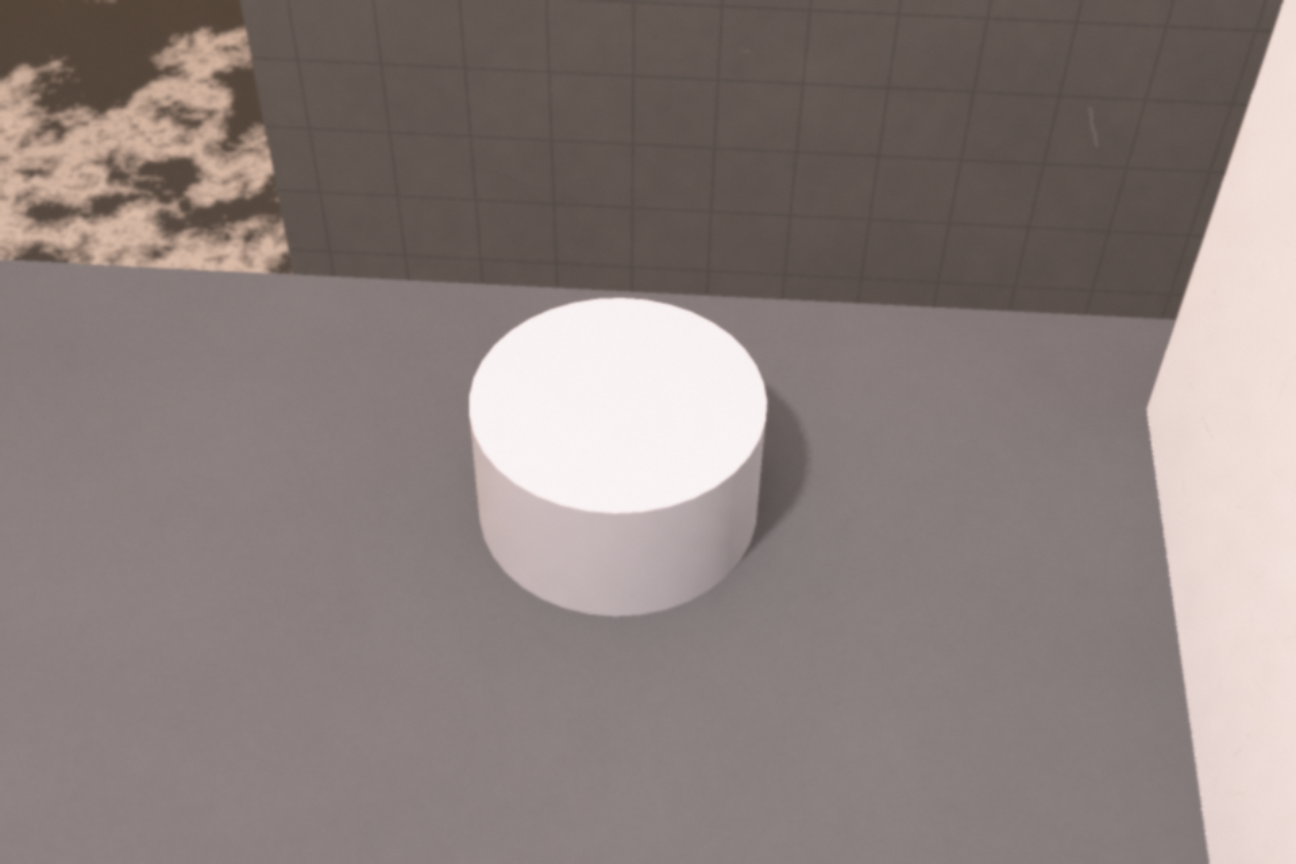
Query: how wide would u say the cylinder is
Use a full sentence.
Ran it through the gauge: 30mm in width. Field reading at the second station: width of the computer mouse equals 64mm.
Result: Measured across, the cylinder comes to 30mm.
